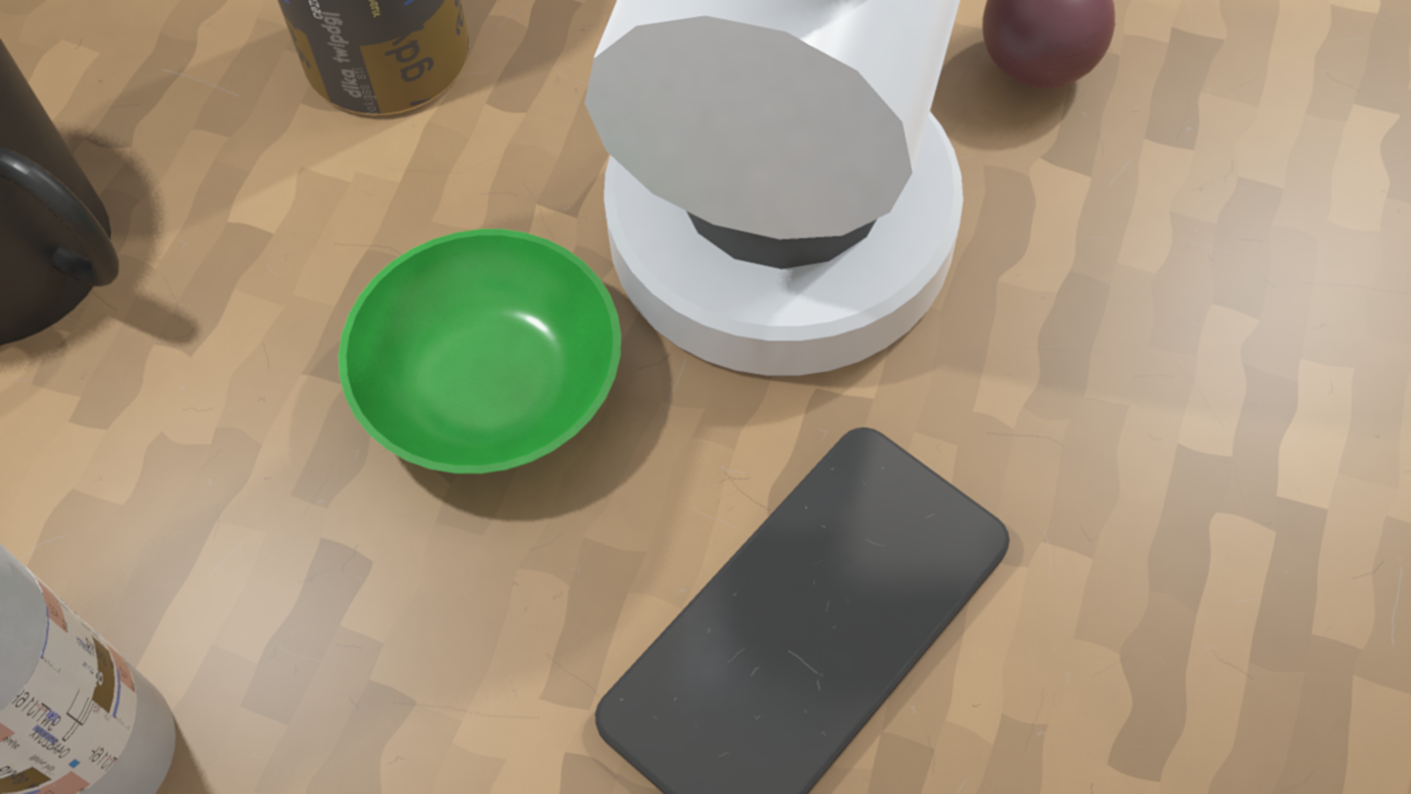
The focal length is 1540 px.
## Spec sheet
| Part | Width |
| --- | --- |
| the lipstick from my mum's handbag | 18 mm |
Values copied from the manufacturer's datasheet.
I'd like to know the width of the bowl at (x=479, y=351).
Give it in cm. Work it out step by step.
Distance from the camera ≈ 58.3 cm
Edges: (339, 351), (619, 351)
Size in the image = 619 − 339 = 280 px
Actual size = distance from the camera × size in the image / focal length = 58.3 × 280 / 1540 = 10.6 cm
